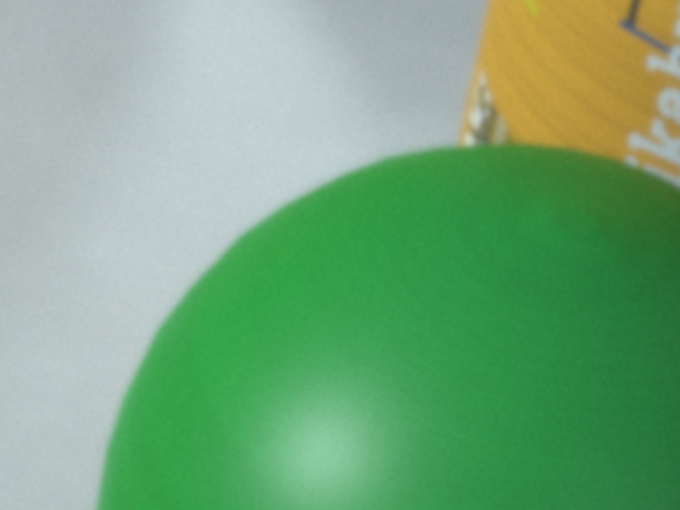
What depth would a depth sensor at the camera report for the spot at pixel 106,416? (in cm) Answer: 55.1 cm
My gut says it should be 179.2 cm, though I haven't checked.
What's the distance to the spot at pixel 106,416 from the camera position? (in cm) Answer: 55.1 cm
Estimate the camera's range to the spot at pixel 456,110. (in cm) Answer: 60.2 cm
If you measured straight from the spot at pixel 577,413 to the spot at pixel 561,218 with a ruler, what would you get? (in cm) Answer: 1.9 cm
